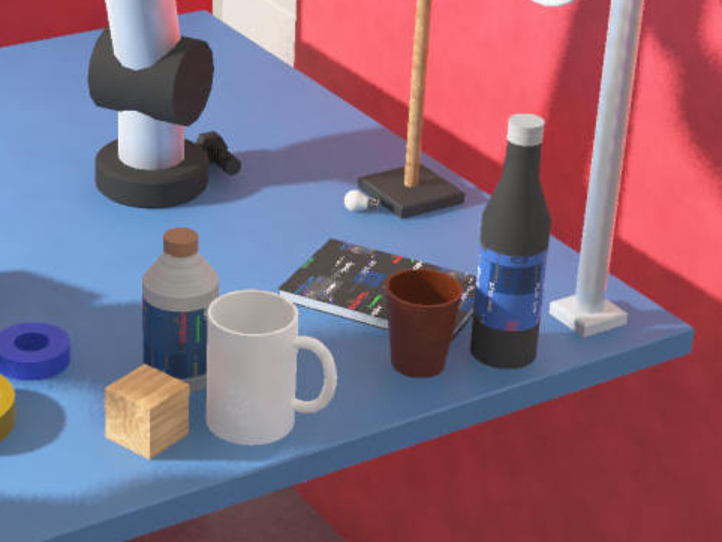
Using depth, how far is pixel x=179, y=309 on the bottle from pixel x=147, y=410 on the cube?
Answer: 11 cm.
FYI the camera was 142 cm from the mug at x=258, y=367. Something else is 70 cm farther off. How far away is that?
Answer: 212 cm.
